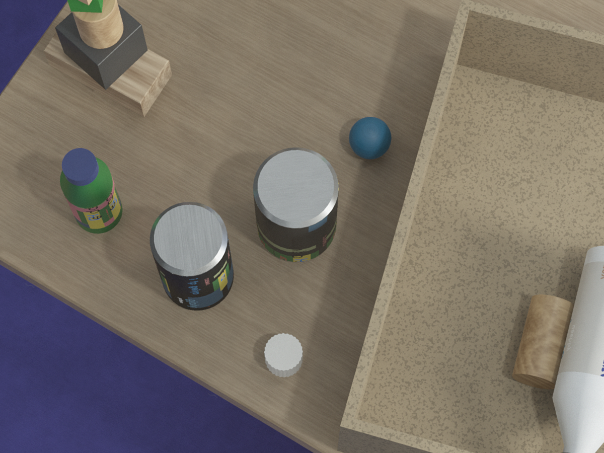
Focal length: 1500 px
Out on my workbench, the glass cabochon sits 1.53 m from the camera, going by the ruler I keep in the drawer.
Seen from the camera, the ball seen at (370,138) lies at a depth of 1.38 m.
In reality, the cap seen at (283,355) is 0.03 m wide.
